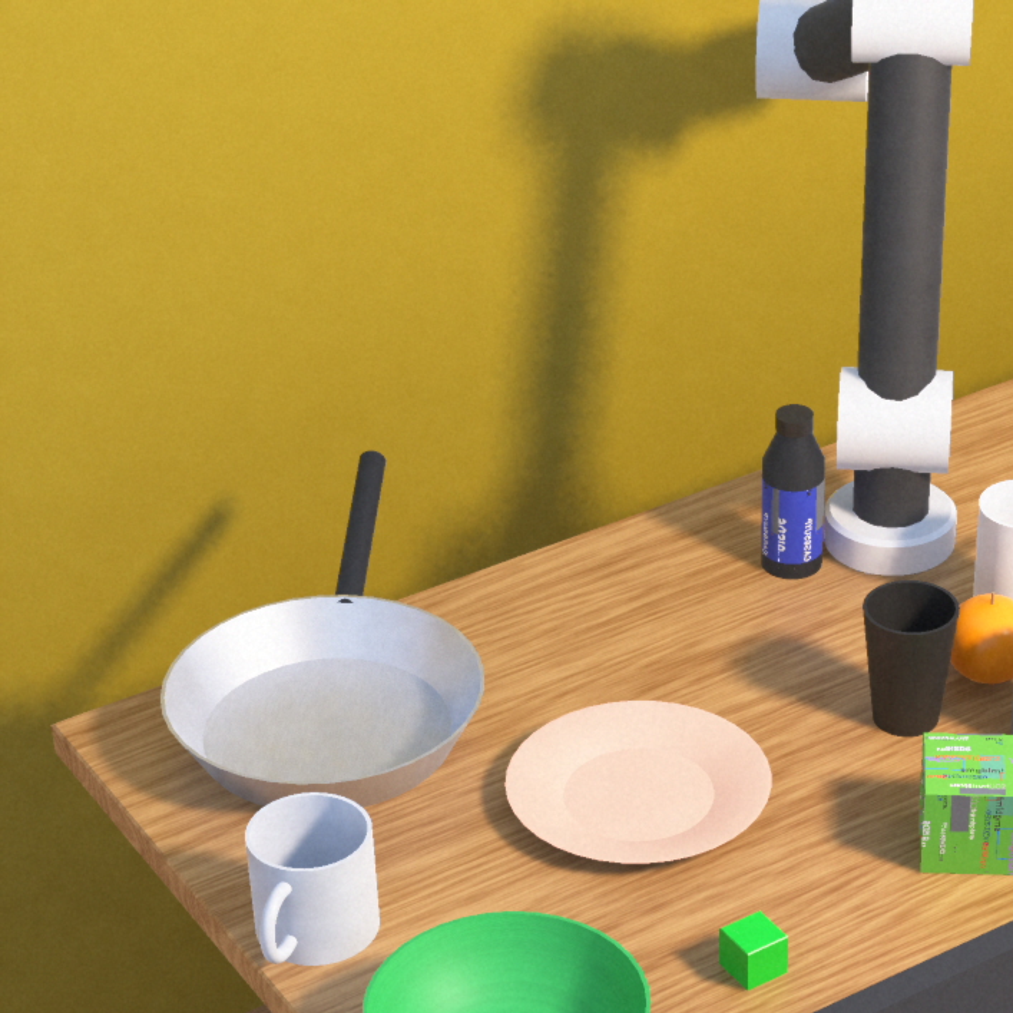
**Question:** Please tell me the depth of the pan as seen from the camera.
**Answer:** about 7.7 feet

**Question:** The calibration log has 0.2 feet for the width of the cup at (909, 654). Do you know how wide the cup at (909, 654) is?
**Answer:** 0.2 feet

